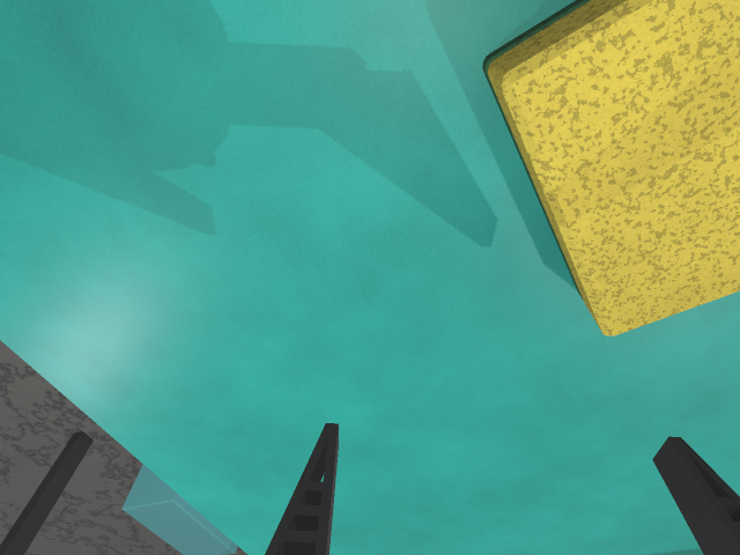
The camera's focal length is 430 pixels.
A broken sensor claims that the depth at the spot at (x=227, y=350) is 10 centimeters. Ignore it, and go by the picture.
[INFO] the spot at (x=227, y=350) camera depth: 17 centimeters
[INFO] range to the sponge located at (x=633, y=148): 10 centimeters
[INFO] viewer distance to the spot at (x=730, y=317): 16 centimeters
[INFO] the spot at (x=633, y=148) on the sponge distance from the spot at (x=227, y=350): 15 centimeters
